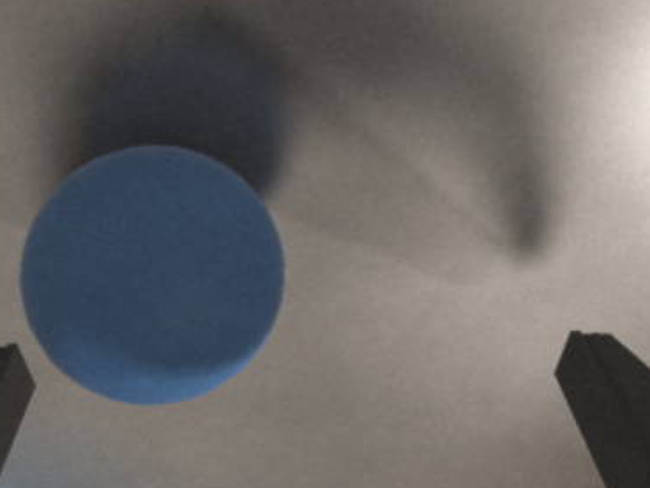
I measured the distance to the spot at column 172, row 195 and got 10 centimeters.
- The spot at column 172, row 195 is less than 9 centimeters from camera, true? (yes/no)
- no
